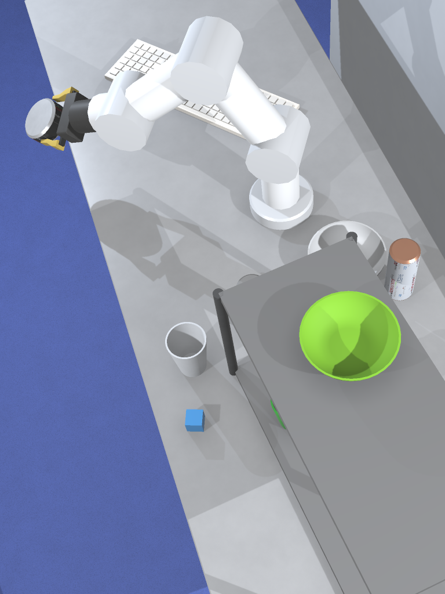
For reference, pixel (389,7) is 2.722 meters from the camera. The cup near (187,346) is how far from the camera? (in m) 2.031 meters from the camera.
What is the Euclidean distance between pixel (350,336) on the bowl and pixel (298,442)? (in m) 0.241 meters
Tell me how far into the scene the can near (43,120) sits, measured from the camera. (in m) Depth: 2.192 meters.
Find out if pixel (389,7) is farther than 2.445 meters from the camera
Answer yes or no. Yes
